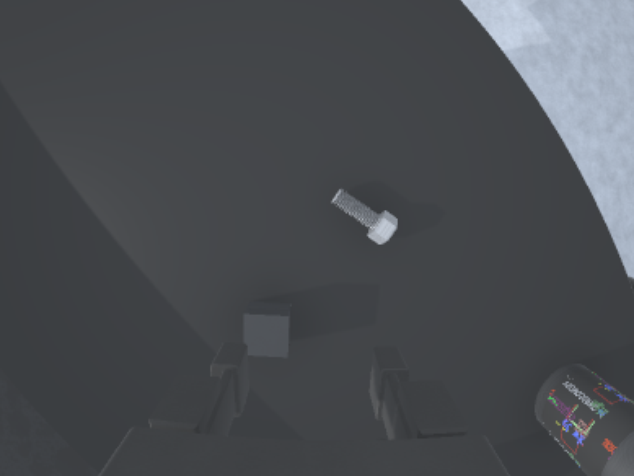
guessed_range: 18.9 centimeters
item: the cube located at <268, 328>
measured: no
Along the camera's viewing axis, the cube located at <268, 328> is 25 centimeters out.
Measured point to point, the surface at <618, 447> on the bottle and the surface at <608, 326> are 13.7 centimeters apart.
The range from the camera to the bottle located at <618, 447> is 18.5 centimeters.
